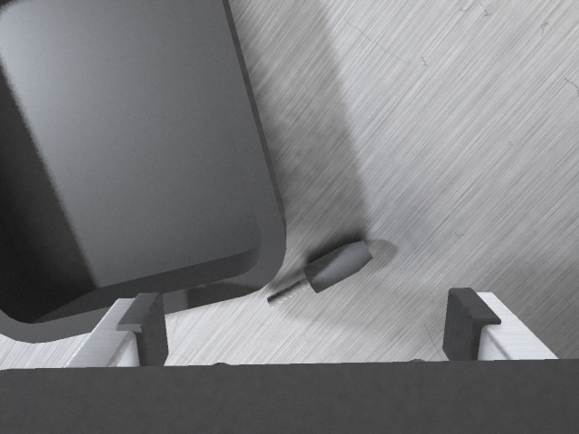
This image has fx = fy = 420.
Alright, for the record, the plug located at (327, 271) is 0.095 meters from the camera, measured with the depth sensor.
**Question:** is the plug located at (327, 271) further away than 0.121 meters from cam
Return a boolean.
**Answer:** False

